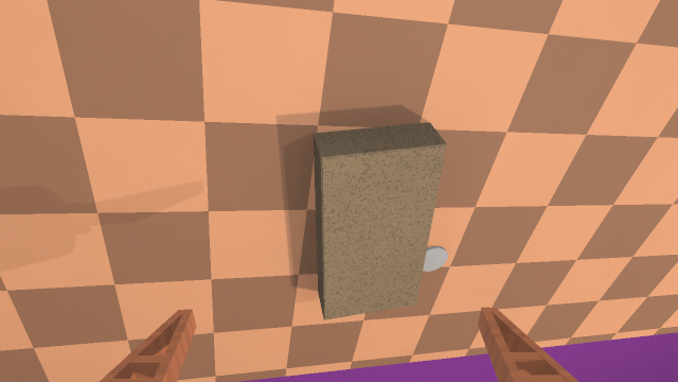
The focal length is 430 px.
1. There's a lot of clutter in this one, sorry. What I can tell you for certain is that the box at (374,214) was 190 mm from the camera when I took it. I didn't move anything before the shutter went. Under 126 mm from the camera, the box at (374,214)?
Nope.
